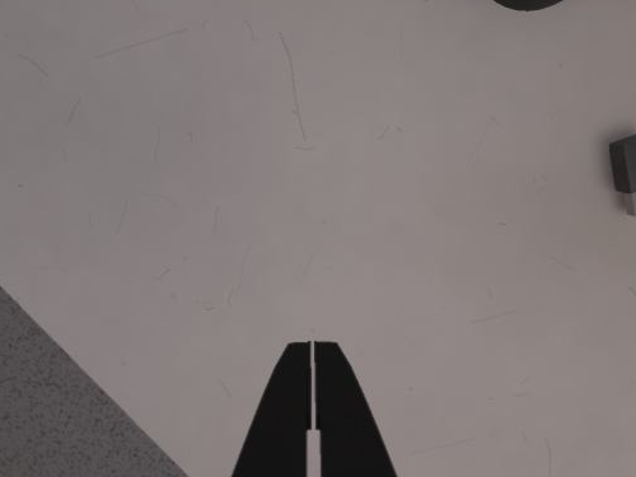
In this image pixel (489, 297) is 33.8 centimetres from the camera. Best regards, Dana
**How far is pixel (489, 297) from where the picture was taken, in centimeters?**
33.8

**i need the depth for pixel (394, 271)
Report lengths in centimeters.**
33.2

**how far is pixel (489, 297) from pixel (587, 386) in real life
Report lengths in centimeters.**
12.2

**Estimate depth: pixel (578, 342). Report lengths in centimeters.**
34.9

